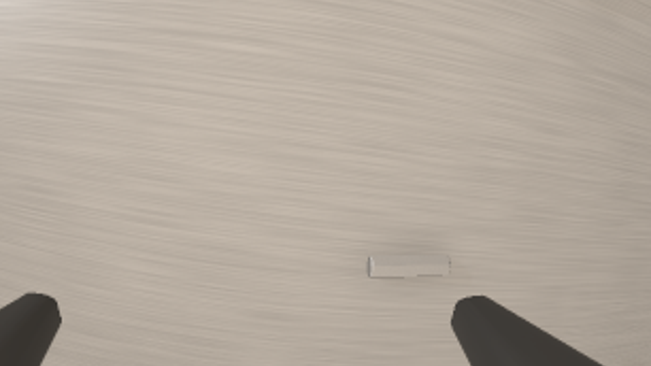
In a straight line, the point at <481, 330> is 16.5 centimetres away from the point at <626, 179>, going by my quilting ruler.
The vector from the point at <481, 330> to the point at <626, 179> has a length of 16.5 centimetres.
